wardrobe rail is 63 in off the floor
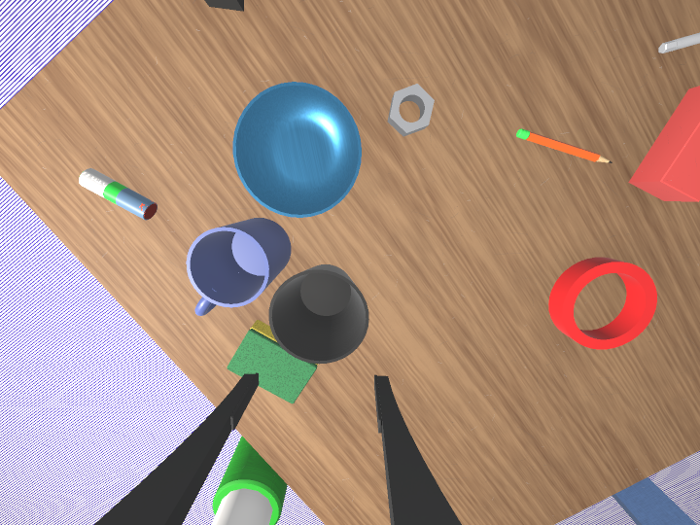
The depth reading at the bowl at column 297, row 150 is 12.7 in.
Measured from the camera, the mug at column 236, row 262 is 13.7 in away.
